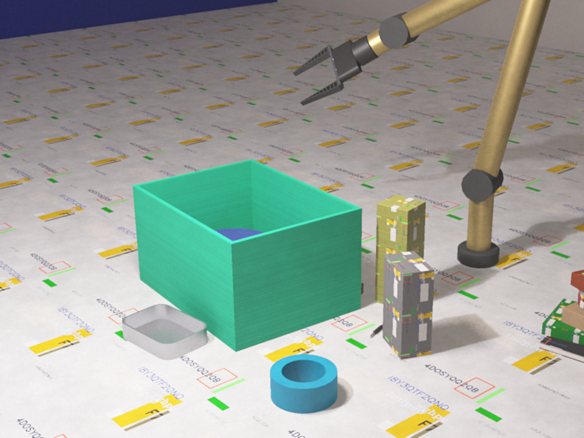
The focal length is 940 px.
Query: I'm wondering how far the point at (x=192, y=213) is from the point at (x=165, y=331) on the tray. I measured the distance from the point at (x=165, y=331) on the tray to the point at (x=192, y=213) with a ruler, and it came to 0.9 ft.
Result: 0.9 ft
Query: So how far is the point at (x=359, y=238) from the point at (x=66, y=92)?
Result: 5.8 ft
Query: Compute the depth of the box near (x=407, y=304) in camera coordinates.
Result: 4.4 ft
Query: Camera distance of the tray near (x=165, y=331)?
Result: 4.8 ft
